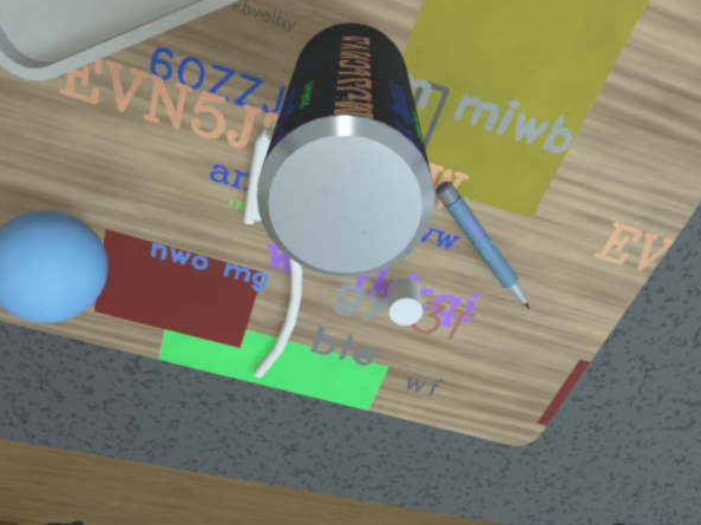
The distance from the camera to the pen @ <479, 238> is 13.1in.
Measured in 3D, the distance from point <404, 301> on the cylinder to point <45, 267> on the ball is 7in.
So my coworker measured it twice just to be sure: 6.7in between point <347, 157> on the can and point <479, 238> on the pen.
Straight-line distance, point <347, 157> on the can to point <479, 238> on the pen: 6.7in.
